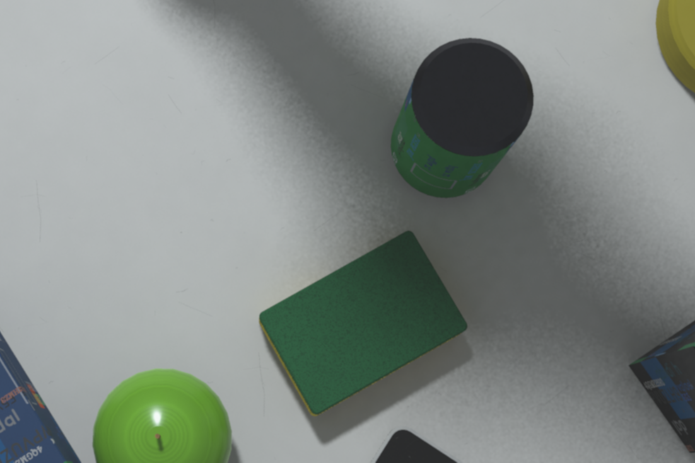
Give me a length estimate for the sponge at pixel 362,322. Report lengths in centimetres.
10.6cm
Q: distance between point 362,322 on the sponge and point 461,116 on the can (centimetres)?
14.5cm
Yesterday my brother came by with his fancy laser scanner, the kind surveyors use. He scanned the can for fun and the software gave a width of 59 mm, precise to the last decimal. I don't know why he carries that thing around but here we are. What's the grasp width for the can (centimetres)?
5.9cm
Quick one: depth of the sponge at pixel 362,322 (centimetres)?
77.3cm
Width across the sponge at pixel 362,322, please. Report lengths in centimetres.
6.4cm
